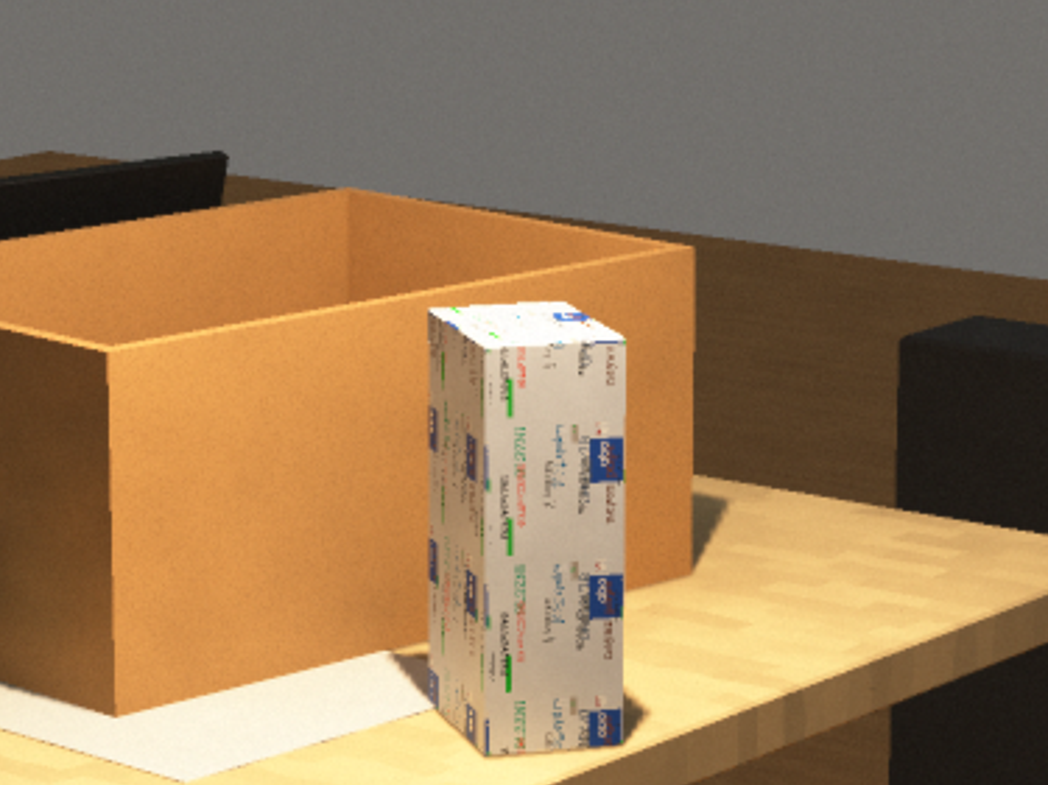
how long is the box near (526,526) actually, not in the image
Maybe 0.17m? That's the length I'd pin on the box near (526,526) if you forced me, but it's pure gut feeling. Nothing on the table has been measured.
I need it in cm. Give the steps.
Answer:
Depth ≈ 193.2 cm
Endpoints: (526, 305), (526, 750)
Apparent span = 750 − 305 = 445 px
Focal length ≈ 4350 px
Physical span = depth × apparent span ÷ focal length = 193.2 × 445 ÷ 4350 = 19.8 cm
